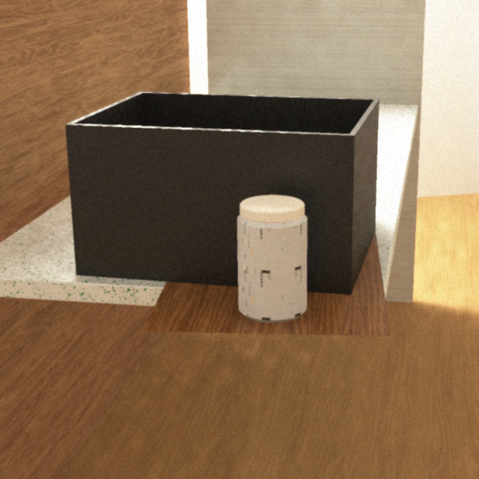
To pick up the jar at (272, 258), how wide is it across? 85 mm, roughly.
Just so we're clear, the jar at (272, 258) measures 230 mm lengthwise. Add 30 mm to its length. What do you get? It works out to 260 mm.
